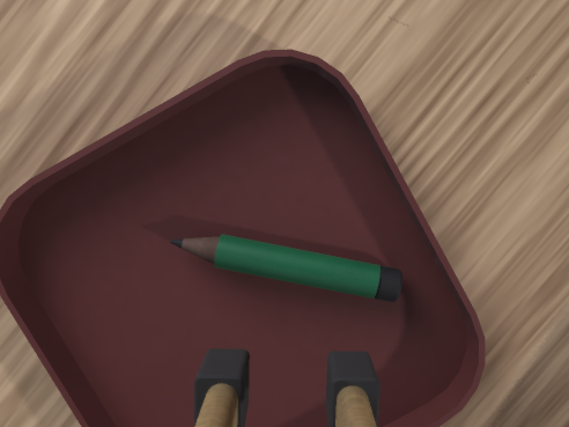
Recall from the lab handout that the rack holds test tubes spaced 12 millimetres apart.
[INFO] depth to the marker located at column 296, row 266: 207 millimetres
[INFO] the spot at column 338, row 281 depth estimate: 207 millimetres
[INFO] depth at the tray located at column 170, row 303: 224 millimetres
